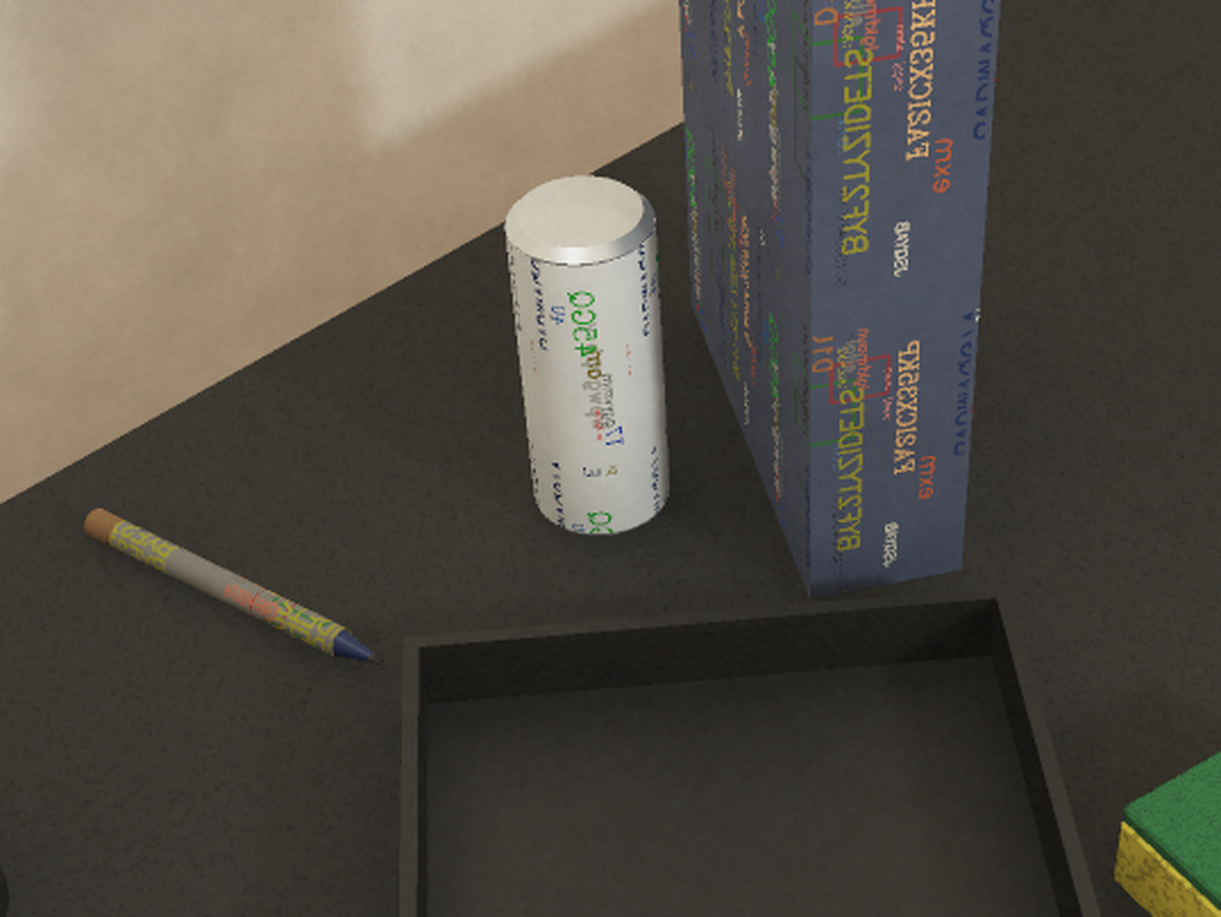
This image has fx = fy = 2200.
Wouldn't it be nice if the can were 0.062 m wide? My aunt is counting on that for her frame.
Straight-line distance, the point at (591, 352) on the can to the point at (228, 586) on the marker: 0.164 m.
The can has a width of 0.051 m.
